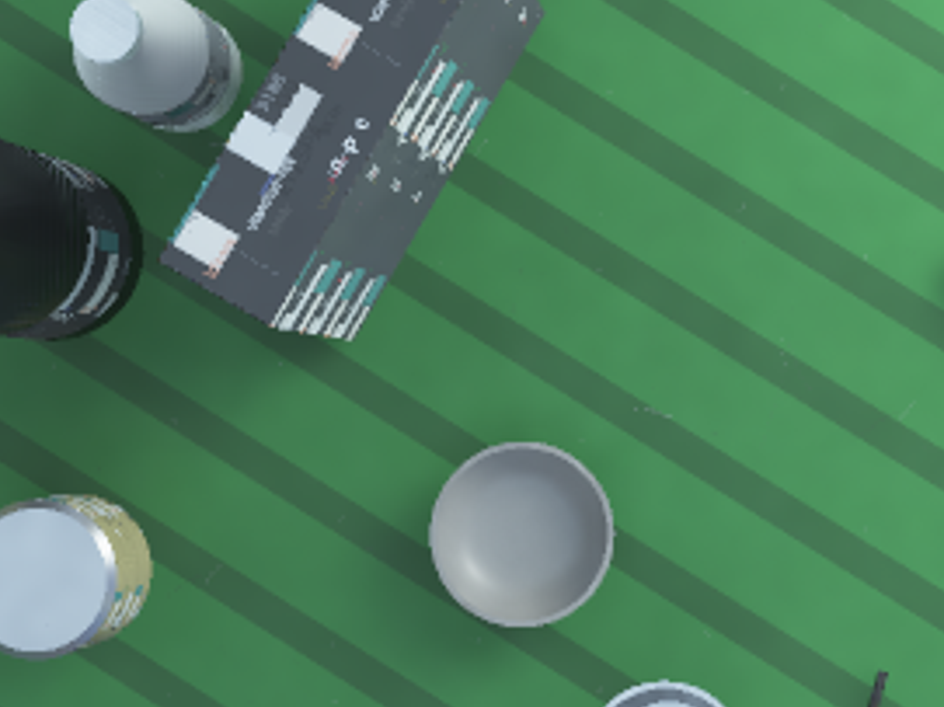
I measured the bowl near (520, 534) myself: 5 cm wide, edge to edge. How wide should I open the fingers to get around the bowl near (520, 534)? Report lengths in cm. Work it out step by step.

Actual size = 5.0 cm (your figure)
So the width is 5.0 cm.
